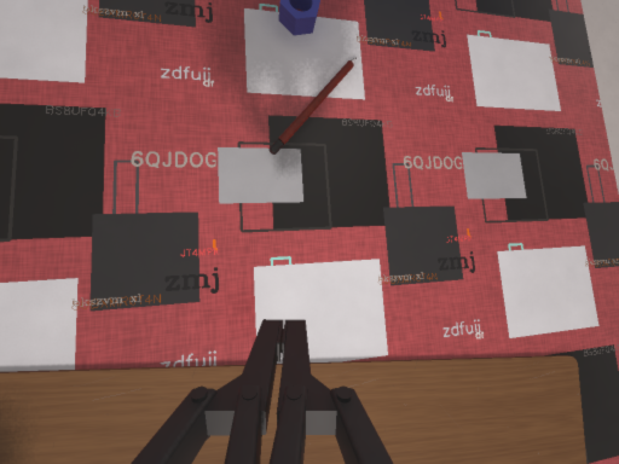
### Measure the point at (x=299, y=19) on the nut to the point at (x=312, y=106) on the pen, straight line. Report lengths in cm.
7.3 cm.

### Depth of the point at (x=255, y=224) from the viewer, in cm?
21.1 cm.

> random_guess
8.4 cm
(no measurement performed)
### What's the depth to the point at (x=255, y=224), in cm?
21.1 cm.

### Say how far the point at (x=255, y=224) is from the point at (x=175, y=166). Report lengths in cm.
7.6 cm.

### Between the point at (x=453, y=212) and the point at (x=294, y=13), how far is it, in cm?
22.2 cm.

